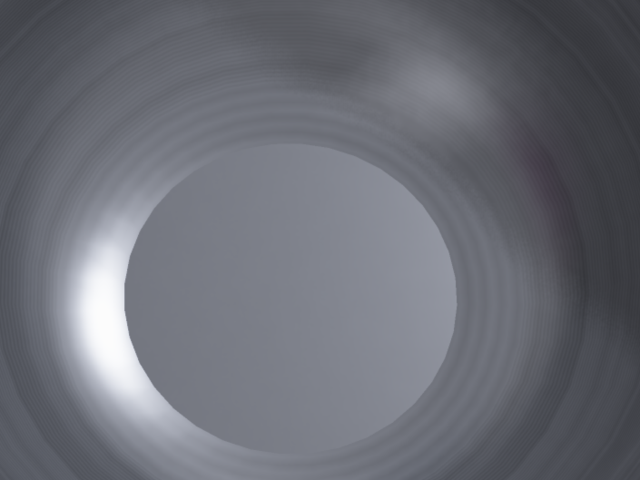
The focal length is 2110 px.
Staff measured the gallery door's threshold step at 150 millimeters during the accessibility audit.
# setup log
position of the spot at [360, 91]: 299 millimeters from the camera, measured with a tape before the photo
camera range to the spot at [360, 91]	299 millimeters
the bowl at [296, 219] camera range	293 millimeters
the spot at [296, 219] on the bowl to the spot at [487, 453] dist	43 millimeters
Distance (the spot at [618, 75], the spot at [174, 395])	73 millimeters
